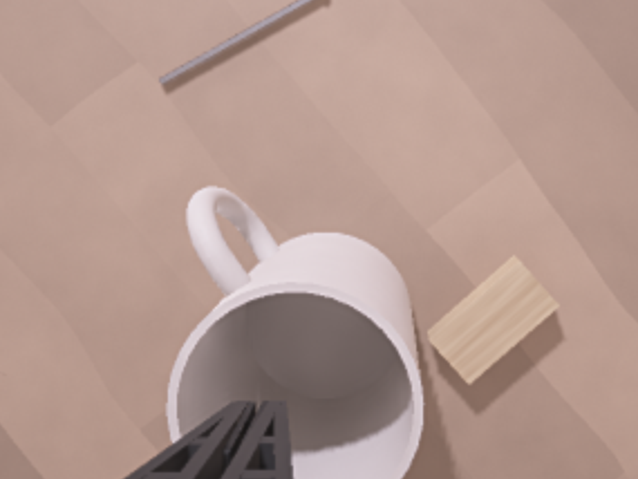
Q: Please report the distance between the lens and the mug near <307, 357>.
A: 31 centimetres
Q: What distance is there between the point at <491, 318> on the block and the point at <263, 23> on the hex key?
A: 16.7 centimetres
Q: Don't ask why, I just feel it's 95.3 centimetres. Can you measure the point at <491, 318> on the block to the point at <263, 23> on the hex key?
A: 16.7 centimetres
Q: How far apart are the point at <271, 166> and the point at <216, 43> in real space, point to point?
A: 6.1 centimetres
